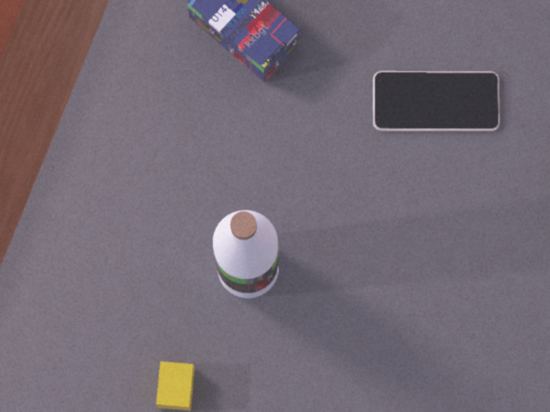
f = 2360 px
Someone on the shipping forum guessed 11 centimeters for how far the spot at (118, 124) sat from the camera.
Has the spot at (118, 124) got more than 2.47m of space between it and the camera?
yes
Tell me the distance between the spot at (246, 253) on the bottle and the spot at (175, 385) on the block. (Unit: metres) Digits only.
0.24
